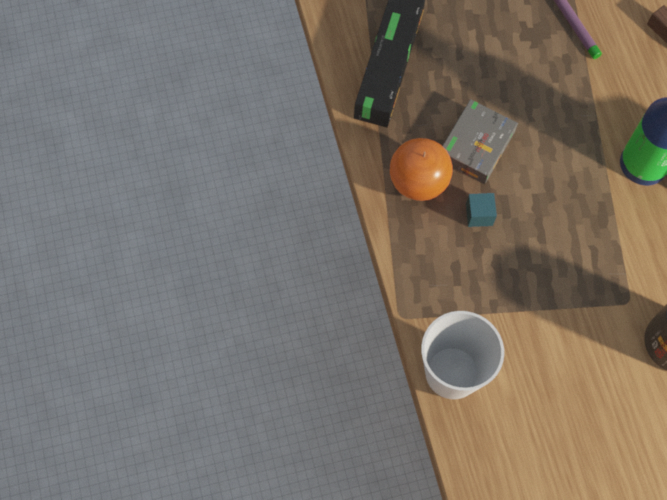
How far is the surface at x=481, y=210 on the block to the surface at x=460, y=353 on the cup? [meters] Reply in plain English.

About 0.18 m apart.

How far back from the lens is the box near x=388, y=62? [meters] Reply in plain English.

I'd estimate 1.41 m.

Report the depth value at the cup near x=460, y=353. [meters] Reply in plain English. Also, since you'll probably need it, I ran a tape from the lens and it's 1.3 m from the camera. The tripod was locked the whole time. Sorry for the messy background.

1.3 m.

